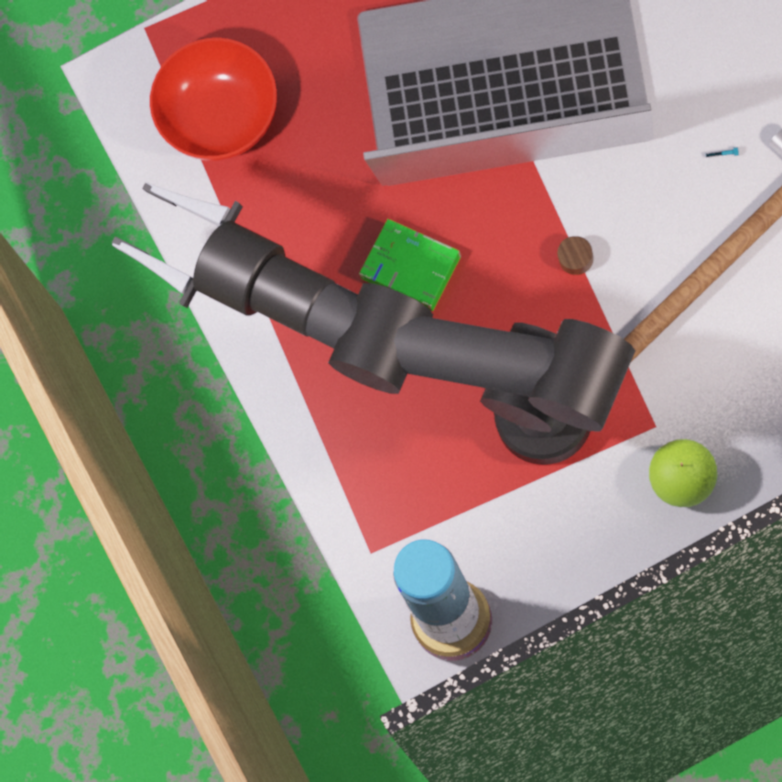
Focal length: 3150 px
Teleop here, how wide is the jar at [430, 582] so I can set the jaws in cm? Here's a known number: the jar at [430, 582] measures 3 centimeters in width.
3 centimeters

